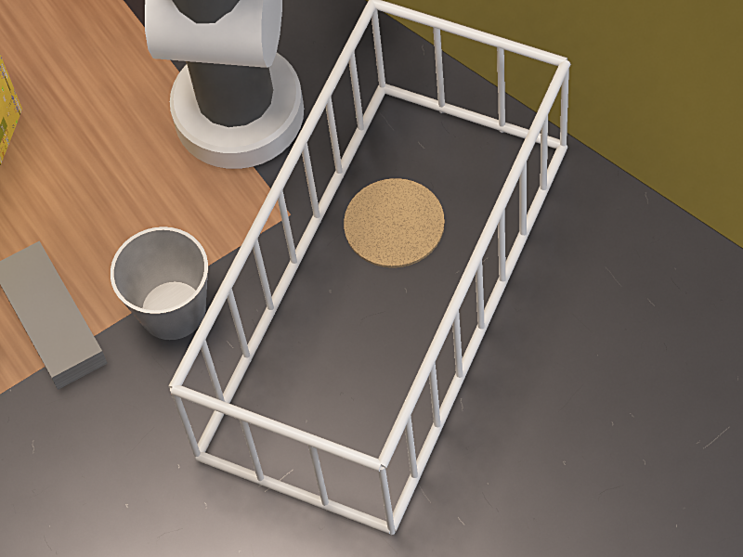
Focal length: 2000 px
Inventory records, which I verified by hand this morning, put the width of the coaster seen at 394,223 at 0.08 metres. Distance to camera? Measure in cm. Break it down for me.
Real span: about 8.0 cm (your figure)
Endpoints: (345, 228), (443, 218)
Apparent span = sqrt((443 - 345)^2 + (228 - 218)^2) = 99 px
Distance = focal length * real span / apparent span = 2000 * 8.0 / 99 = 161.6 cm
